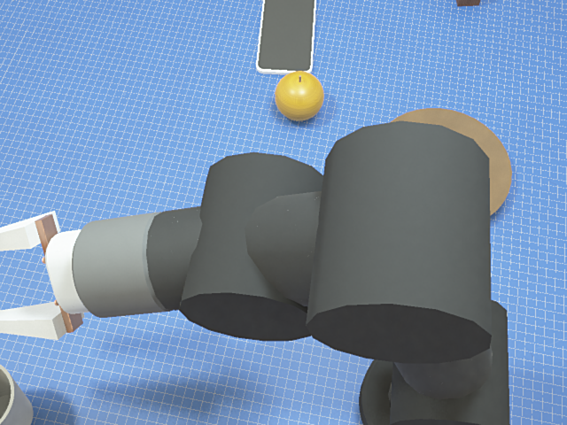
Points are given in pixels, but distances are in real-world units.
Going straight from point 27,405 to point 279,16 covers 59 centimeters.
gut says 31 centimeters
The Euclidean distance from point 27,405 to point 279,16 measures 59 centimeters.
